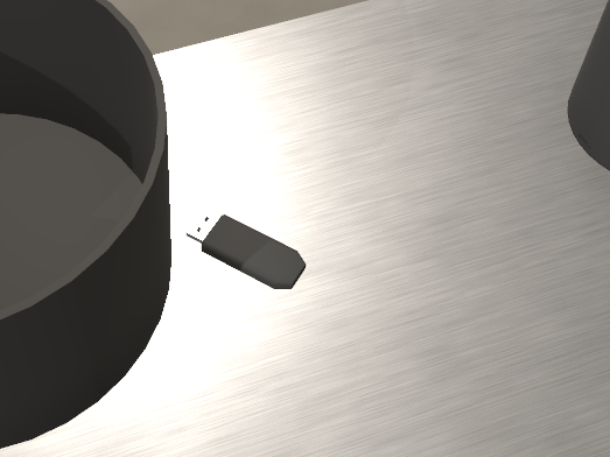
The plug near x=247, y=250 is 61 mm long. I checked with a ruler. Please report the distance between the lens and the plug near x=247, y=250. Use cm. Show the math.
Physical size = 6.1 cm (as stated)
Endpoints: (192, 223), (299, 276)
Size in pixels = √((299 − 192)² + (276 − 223)²) = 119 px
Focal length ≈ 1070 px
Depth = focal length × physical size ÷ size in pixels = 1070 × 6.1 ÷ 119 = 54.8 cm
